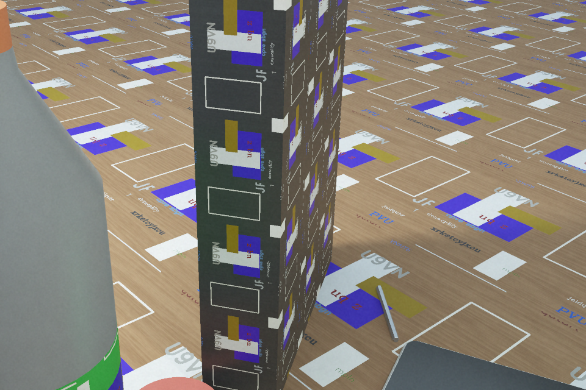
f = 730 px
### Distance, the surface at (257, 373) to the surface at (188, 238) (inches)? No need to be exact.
10

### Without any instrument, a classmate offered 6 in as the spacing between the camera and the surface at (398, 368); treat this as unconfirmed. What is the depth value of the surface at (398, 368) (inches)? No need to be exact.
22

